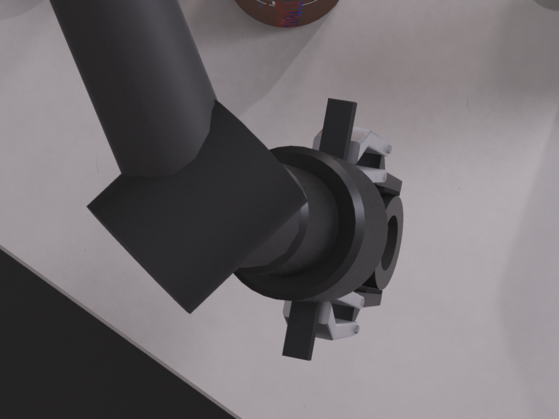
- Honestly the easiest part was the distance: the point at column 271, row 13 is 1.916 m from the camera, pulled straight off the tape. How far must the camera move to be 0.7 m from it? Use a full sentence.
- Going by the figure you gave, it's 1.216 m.
